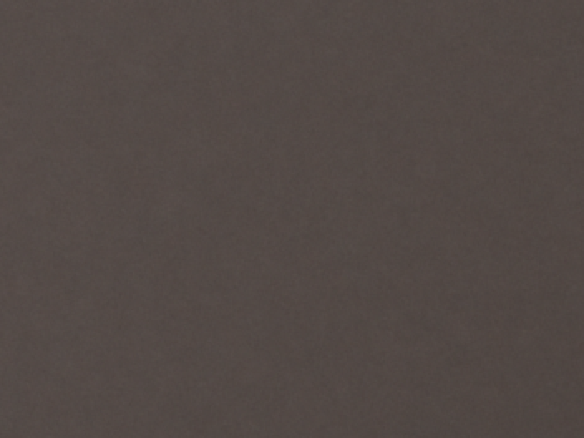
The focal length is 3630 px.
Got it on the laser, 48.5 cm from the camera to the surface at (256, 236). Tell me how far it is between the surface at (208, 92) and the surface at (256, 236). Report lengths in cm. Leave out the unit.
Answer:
2.6
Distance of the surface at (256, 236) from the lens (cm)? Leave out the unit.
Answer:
48.5
